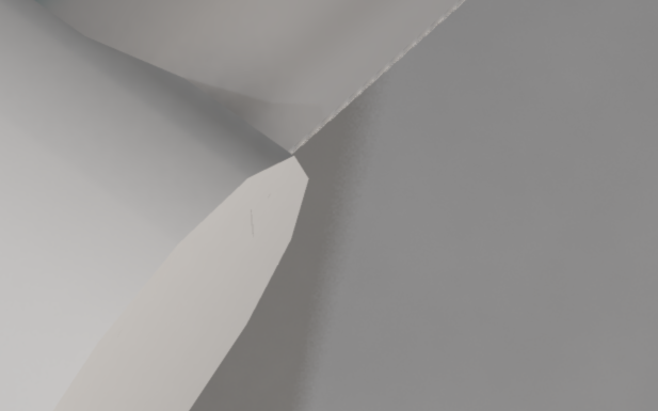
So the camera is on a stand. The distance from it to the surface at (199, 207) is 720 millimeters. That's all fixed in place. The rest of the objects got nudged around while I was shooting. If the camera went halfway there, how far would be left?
360 millimeters
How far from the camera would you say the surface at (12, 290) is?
Approx. 711 millimeters
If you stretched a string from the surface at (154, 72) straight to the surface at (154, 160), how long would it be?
Approx. 28 millimeters
